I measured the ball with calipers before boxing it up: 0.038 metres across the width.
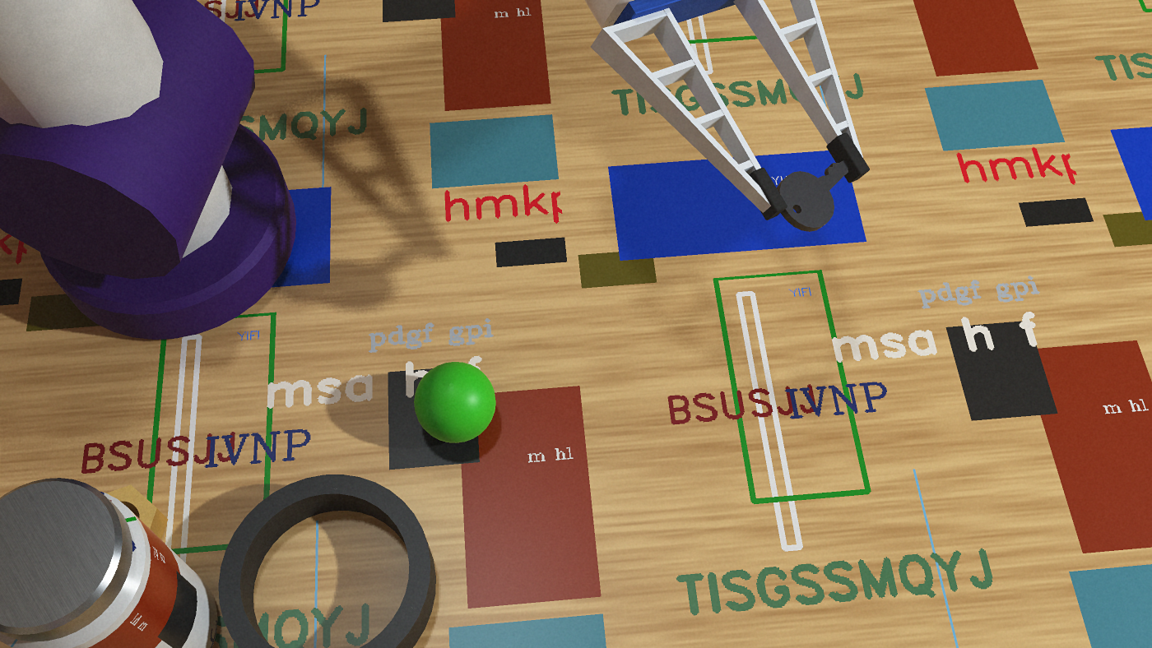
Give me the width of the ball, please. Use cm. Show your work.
True size = 3.8 cm (your figure)
So the width is 3.8 cm.
